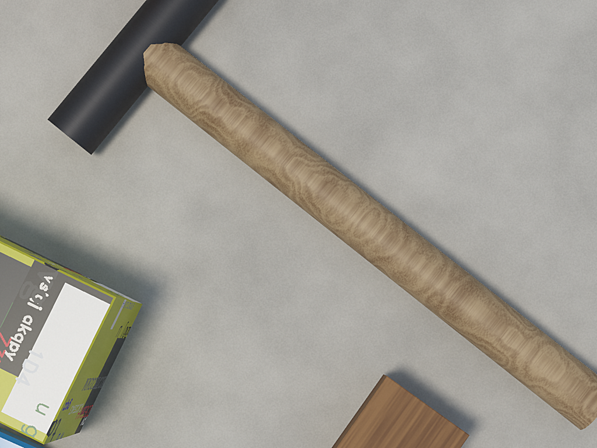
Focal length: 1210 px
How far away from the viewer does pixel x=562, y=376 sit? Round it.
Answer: 55 cm
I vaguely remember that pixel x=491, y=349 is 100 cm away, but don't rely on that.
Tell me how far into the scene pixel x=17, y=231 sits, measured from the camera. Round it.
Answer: 59 cm
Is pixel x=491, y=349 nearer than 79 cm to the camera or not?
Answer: Yes
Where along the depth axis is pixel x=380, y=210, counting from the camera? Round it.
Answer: 56 cm
